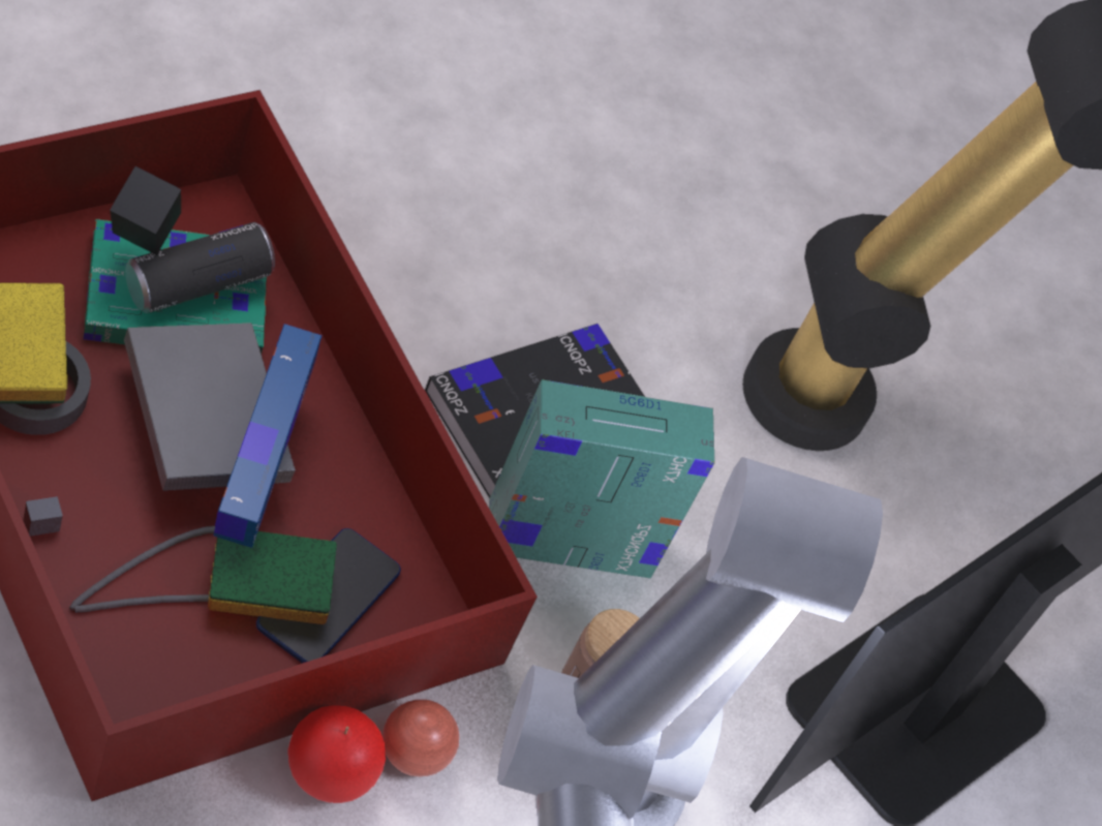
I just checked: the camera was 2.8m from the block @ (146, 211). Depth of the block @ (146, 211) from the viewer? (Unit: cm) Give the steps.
Distance from the camera ≈ 280.0 cm (from the question)
So the depth is 280.0 cm.
